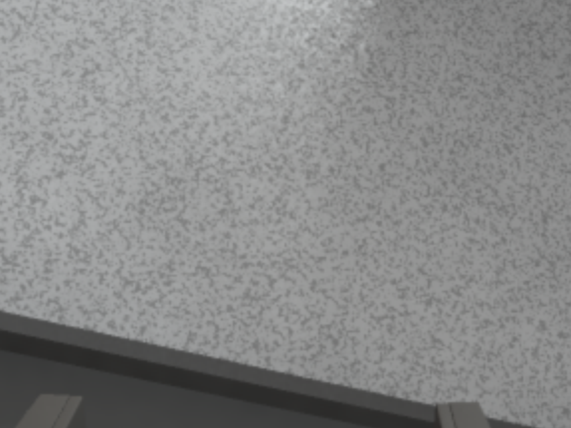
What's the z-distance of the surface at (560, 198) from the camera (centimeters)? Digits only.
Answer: 37.4
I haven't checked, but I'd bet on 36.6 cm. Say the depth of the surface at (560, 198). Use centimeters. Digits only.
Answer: 37.4
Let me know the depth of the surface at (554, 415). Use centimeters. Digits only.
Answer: 31.7
